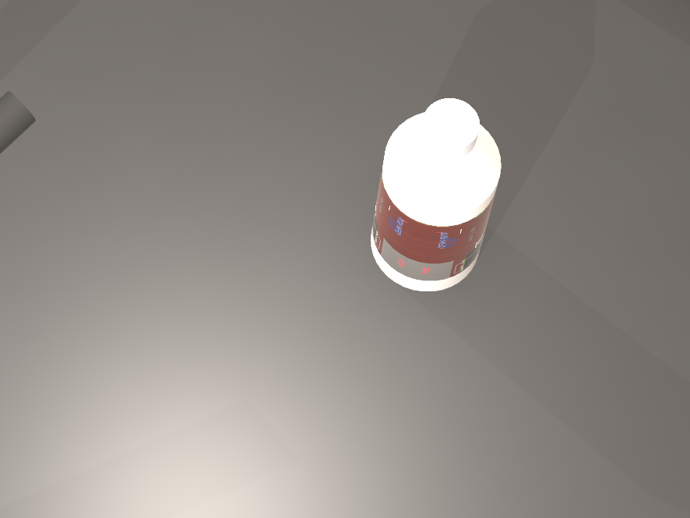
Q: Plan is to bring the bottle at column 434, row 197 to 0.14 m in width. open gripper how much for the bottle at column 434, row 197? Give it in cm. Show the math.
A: Depth ≈ 125.6 cm
Opposite edges: (379, 183), (491, 205)
Size in pixels = √((491 − 379)² + (205 − 183)²) = 114 px
Focal length ≈ 2310 px
Actual size = depth × size in pixels ÷ focal length = 125.6 × 114 ÷ 2310 = 6.2 cm
